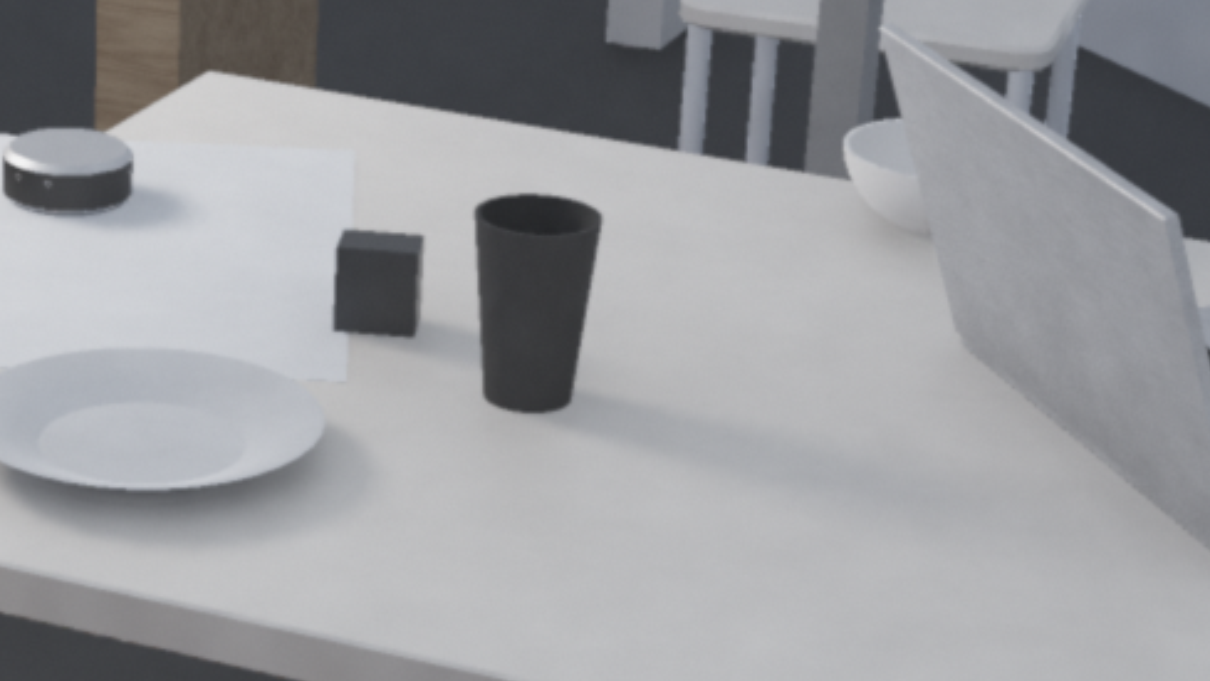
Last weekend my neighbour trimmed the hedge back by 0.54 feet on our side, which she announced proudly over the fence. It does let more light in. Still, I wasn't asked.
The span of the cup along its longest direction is 0.4 feet.
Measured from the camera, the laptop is 6.2 feet away.
